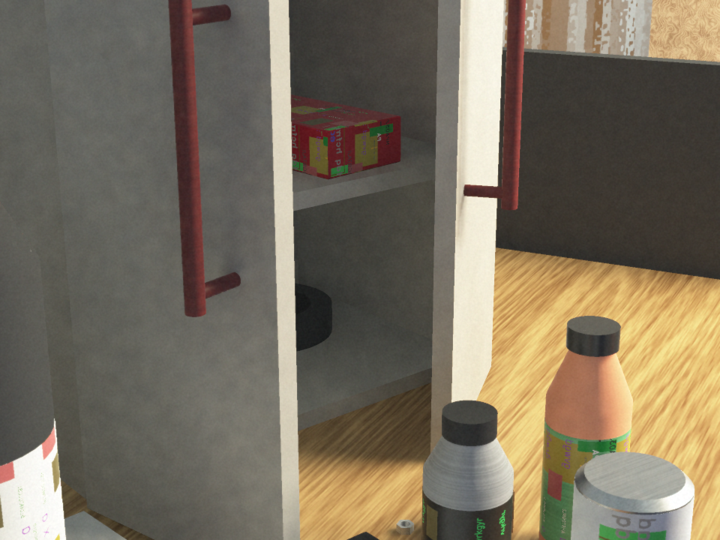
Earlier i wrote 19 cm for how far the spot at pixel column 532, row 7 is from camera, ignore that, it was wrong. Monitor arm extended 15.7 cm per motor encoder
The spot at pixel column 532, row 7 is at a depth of 424.2 cm.
